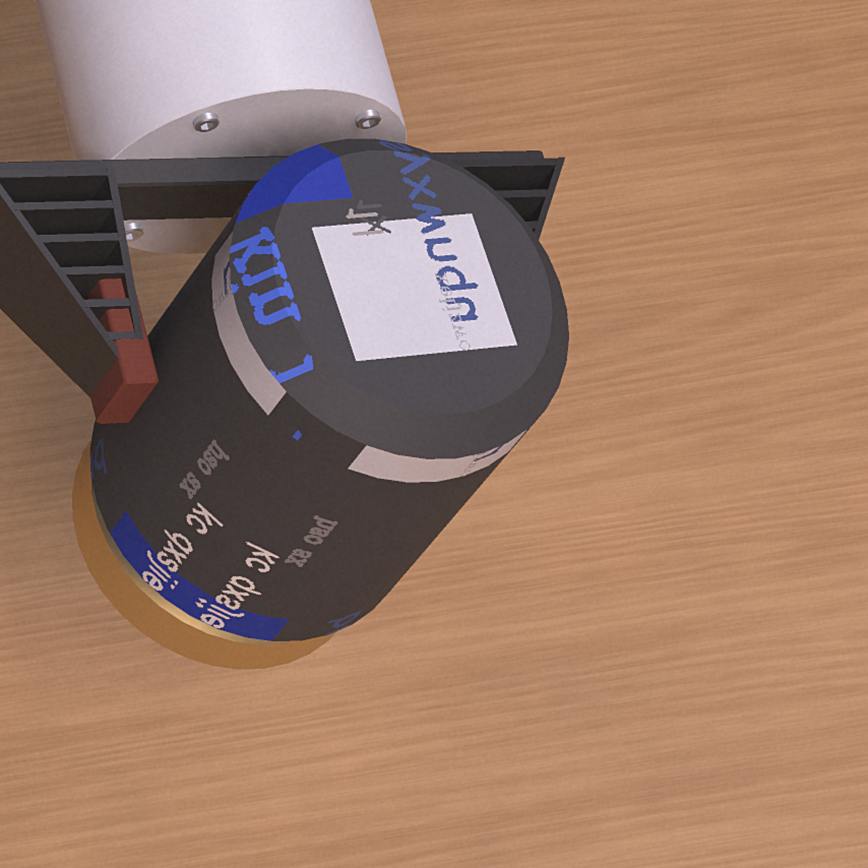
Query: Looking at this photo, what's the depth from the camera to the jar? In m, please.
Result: 0.965 m.
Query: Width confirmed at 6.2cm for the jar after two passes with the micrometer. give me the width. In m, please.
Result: 0.062 m.
